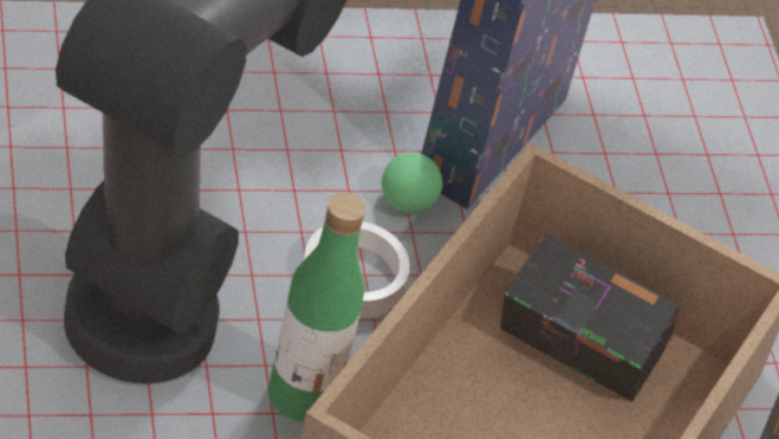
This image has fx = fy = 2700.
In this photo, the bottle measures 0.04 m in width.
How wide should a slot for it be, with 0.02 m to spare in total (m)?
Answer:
0.06
